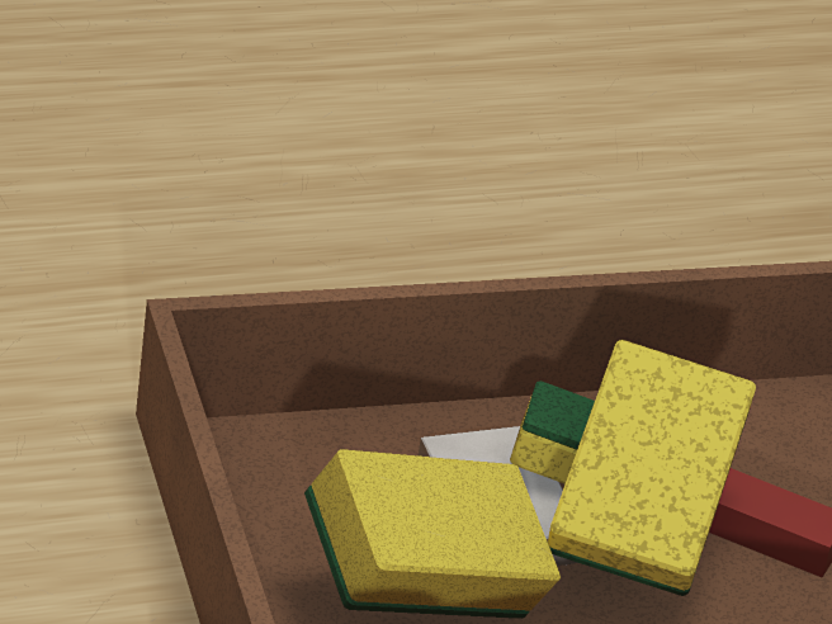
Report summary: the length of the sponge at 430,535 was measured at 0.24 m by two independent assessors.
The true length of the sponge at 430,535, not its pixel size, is 0.24 m.
